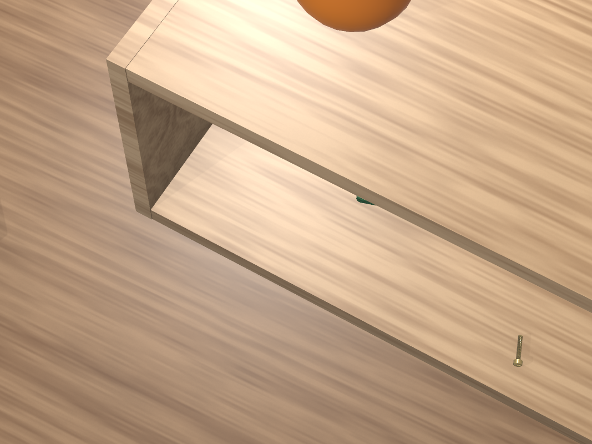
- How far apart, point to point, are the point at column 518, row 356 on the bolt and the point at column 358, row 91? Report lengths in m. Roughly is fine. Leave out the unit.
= 0.21
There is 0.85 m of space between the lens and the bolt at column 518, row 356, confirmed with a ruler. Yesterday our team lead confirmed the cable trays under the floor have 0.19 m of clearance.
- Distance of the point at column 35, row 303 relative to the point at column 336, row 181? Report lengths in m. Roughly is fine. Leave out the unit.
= 0.26
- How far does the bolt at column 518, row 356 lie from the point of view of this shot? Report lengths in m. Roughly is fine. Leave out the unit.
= 0.85
